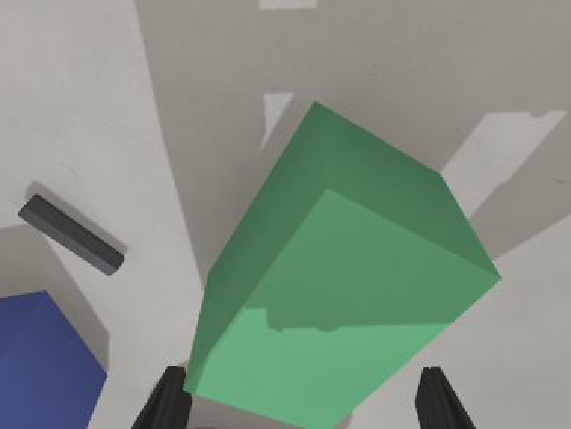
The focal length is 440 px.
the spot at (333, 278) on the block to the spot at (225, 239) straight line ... 6 cm
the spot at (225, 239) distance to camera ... 14 cm
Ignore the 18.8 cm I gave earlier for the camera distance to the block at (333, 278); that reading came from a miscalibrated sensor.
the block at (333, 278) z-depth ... 8.8 cm
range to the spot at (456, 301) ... 9.1 cm
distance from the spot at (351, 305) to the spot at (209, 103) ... 6.3 cm
